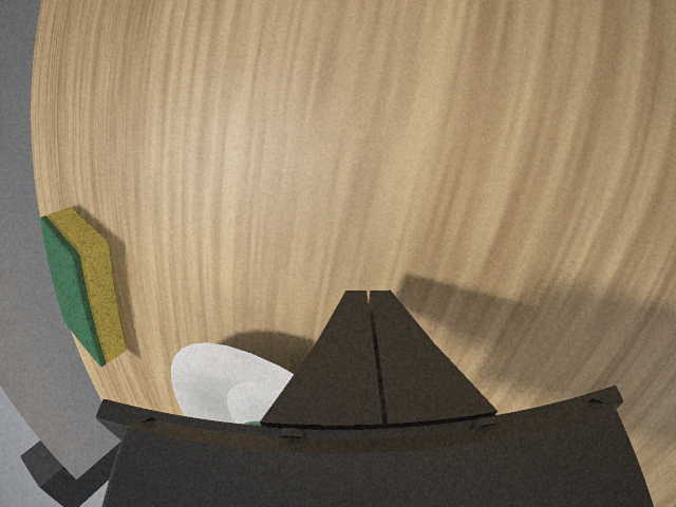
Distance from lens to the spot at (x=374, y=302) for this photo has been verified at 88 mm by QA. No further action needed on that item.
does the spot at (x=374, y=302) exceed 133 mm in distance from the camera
no
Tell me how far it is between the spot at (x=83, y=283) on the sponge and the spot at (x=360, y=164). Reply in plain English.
As the crow flies, the spot at (x=83, y=283) on the sponge to the spot at (x=360, y=164) is 192 mm.
